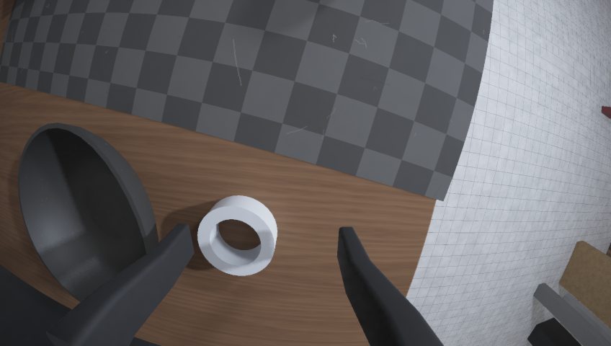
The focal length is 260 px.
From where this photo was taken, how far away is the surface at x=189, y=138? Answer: 6 inches
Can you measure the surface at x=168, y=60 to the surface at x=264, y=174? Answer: 3.8 inches
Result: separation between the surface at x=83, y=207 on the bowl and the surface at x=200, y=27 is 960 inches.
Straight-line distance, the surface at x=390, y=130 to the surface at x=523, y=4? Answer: 51 inches
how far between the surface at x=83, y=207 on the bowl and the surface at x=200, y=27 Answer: It looks closer to 6.6 inches, so I'd double-check that 960 inches.
